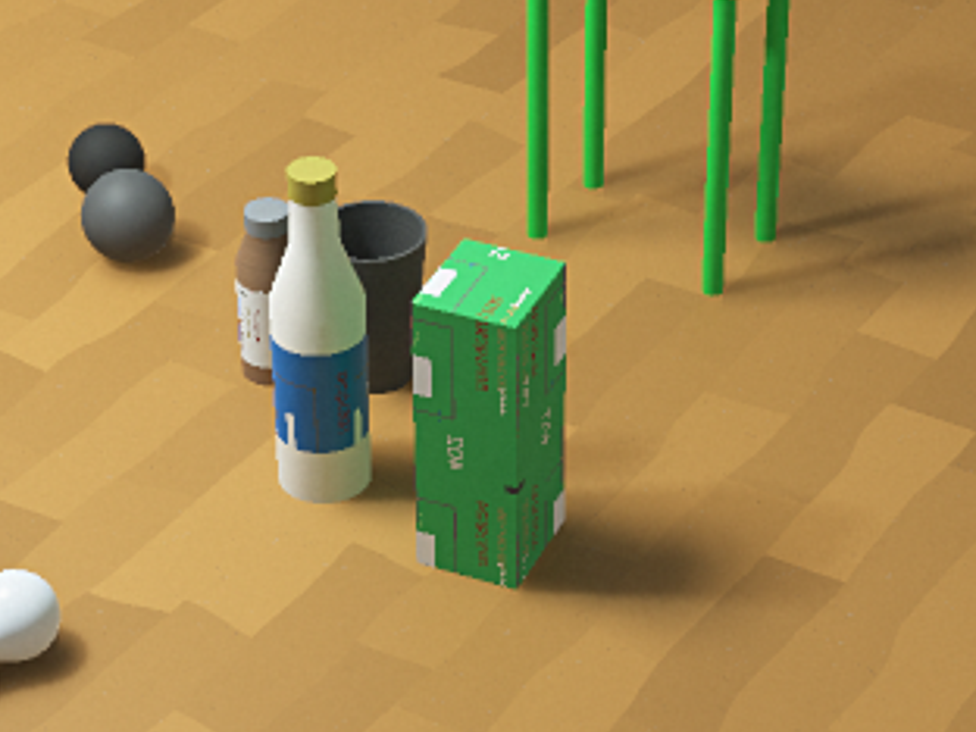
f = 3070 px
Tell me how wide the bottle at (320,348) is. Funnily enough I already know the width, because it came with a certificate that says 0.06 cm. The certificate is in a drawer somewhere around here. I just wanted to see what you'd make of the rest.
0.06 cm can't be right. It looks like about 0.06m.
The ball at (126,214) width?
0.06m
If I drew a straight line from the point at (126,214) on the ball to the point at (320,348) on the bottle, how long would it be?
0.31m
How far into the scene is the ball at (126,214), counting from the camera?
2.15m
